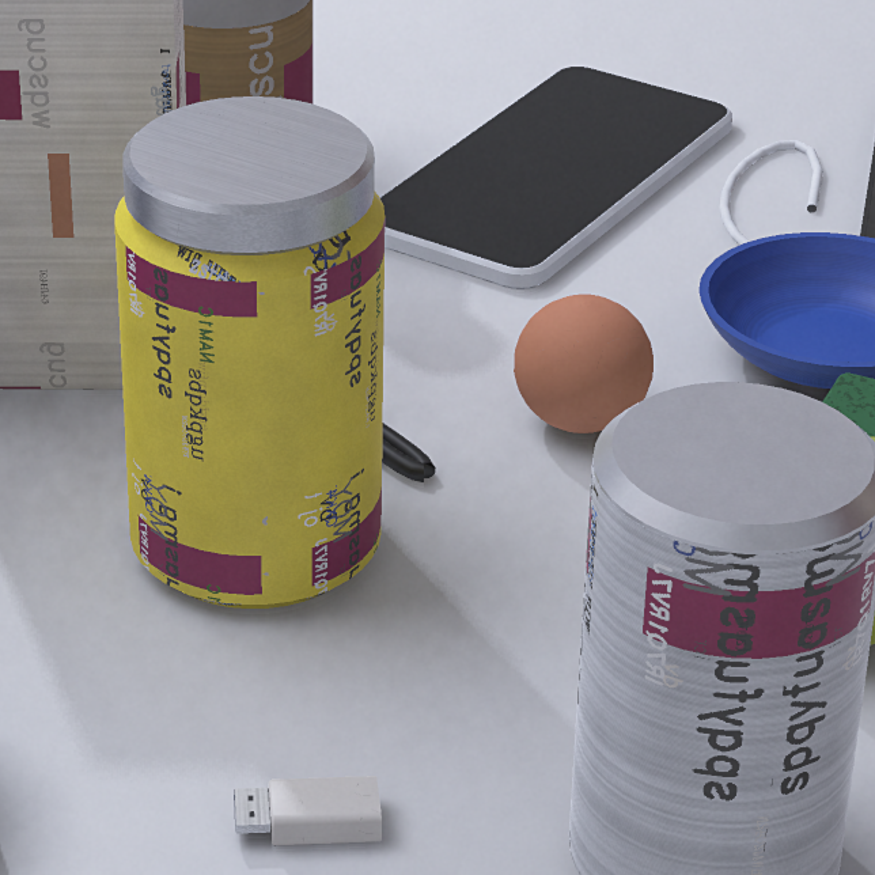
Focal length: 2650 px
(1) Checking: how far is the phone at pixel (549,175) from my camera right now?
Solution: ~95.3 centimetres
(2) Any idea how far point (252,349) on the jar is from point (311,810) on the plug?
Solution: ~12.2 centimetres
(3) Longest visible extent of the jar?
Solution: ~14.2 centimetres
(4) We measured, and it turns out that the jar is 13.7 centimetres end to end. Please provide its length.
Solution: 13.7 centimetres
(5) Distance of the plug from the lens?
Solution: ~64.1 centimetres
